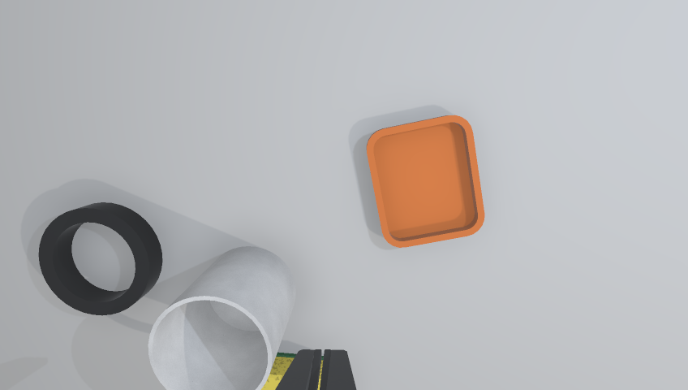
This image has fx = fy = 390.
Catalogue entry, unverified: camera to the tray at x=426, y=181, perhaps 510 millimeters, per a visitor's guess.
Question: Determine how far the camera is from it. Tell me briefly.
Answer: Looks like 351 millimeters.

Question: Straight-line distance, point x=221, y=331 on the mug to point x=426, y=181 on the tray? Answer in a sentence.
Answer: The distance is about 234 millimeters.

